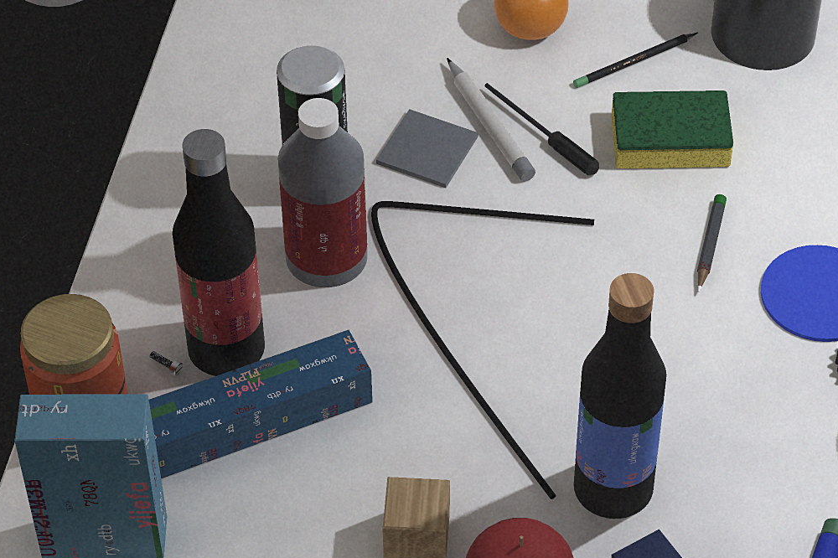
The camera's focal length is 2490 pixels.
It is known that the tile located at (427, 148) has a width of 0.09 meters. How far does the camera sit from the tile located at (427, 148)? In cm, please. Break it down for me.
Actual span ≈ 9.0 cm (your figure)
Edges: (392, 135), (462, 160)
Span in the image = √((462 − 392)² + (160 − 135)²) = 74 px
Depth = focal length × actual span / span in the image = 2490 × 9.0 / 74 = 302.8 cm
